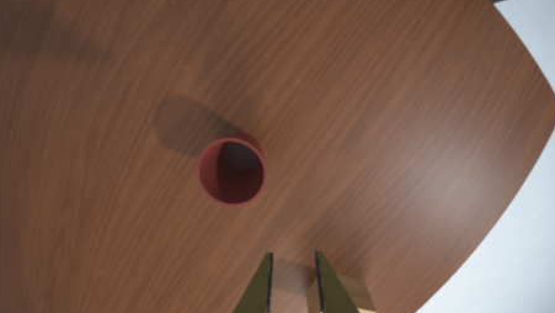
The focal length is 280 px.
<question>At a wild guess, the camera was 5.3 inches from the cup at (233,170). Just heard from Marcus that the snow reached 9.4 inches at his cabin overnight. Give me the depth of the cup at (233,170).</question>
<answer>13.3 inches</answer>
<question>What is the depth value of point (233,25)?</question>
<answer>11.9 inches</answer>
